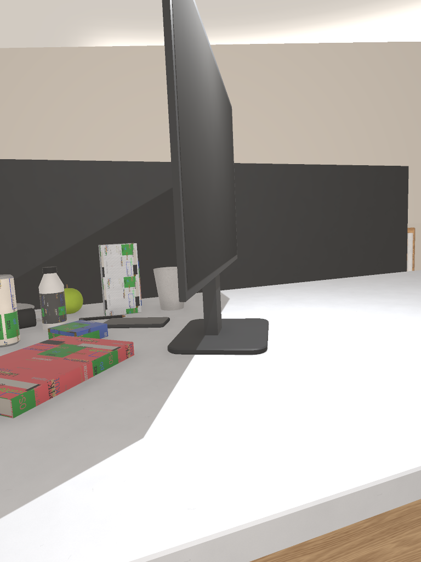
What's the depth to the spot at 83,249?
1.292 metres.
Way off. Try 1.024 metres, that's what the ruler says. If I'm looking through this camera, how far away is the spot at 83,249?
1.024 metres.
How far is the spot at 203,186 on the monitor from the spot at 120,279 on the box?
0.397 metres.
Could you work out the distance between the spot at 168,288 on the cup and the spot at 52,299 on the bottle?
0.223 metres.
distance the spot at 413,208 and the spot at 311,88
1.174 metres.
